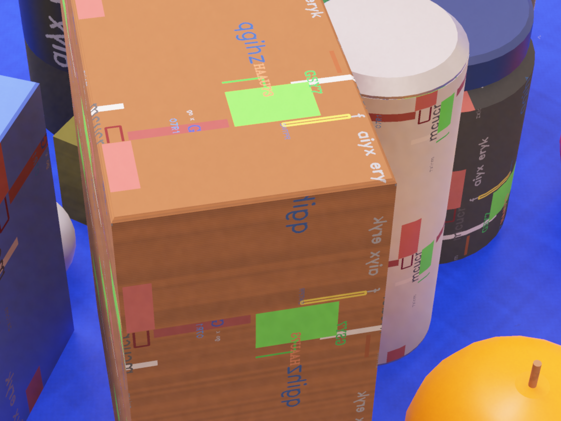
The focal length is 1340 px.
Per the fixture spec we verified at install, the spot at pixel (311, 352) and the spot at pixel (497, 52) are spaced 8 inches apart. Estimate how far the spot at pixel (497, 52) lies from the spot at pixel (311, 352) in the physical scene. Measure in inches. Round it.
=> 8 inches
